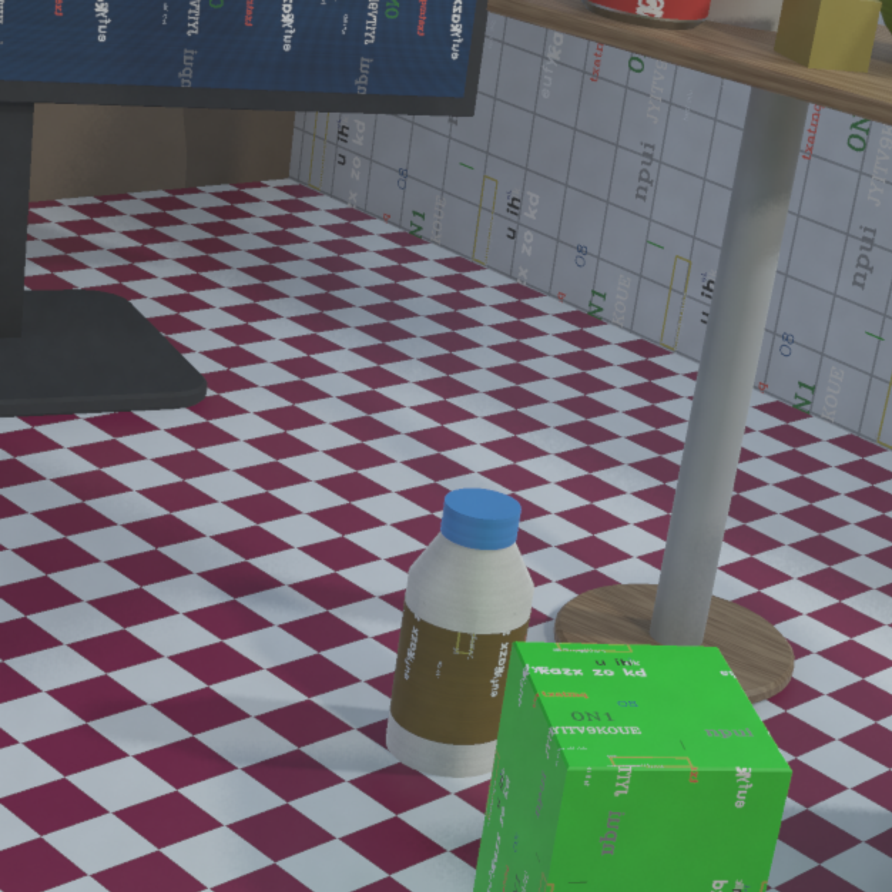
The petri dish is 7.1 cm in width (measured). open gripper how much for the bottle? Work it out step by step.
Depth ~ 83.3 cm
Edges: (402, 624), (522, 641)
Size in the image = sqrt((522 - 402)**2 + (641 - 624)**2) = 121 px
Focal length ~ 2120 px
Physical size = depth * size in the image / focal length = 83.3 * 121 / 2120 = 4.8 cm
